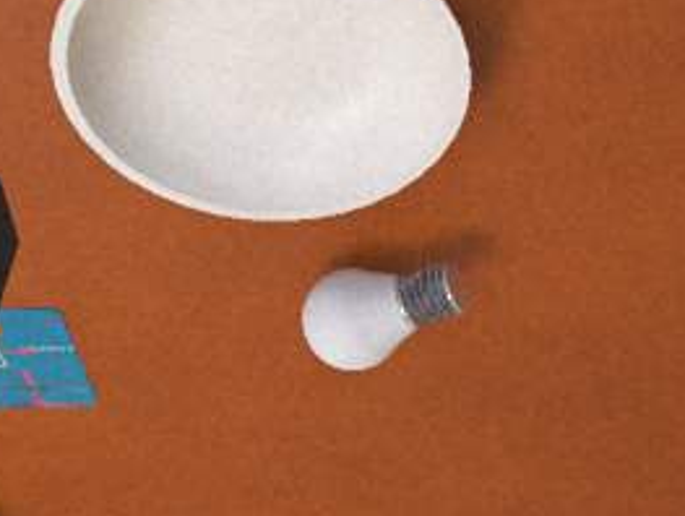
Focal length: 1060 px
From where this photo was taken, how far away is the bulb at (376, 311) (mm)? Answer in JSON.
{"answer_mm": 269}
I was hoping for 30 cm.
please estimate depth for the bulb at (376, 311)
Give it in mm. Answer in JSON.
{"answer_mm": 269}
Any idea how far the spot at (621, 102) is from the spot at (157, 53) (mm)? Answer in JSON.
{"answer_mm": 103}
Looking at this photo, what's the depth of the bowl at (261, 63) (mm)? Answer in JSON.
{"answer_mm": 223}
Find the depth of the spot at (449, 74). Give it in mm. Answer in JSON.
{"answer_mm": 208}
